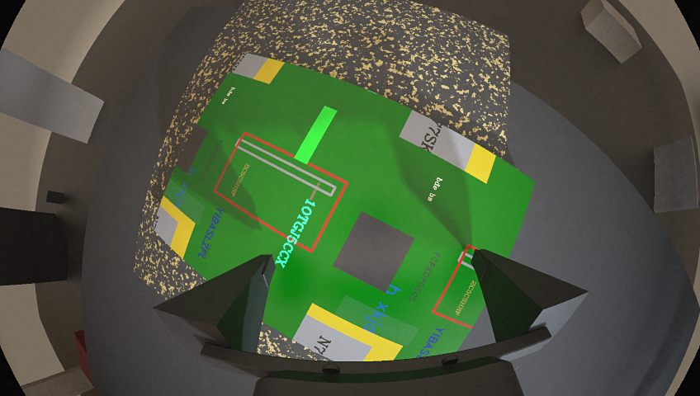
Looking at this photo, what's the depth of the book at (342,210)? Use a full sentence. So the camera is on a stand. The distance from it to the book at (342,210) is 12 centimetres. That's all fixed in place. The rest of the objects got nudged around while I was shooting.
Relative to the camera, the book at (342,210) sits at a depth of 12 centimetres.
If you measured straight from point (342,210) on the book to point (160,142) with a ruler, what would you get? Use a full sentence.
The segment joining point (342,210) on the book and point (160,142) has a length of 17.4 centimetres.
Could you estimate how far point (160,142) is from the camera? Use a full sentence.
In camera coordinates, point (160,142) has a depth of 15.5 centimetres.
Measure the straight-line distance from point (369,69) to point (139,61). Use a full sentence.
From point (369,69) to point (139,61) it is 204.2 centimetres.
